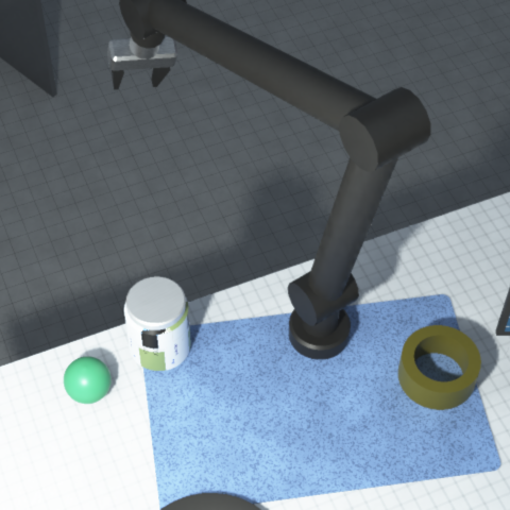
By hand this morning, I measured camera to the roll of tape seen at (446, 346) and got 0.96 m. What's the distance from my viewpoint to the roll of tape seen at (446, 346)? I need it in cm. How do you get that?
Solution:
Distance ≈ 96.0 cm (as stated)
So the depth is 96.0 cm.
